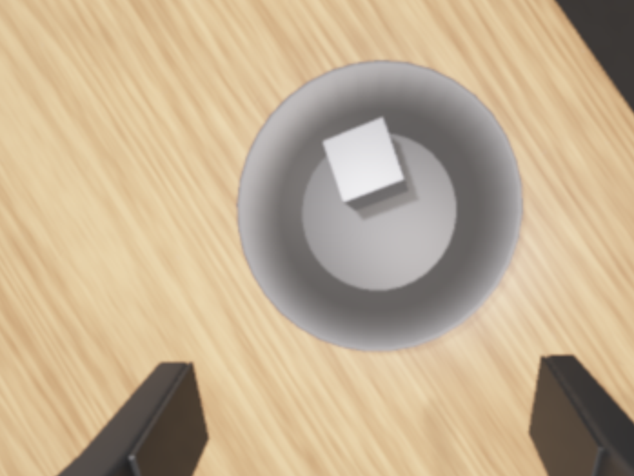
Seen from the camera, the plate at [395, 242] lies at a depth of 32.8 centimetres.
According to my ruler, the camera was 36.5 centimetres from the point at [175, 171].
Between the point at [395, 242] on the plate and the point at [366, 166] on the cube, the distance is 5.9 centimetres.
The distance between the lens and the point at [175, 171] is 36.5 centimetres.
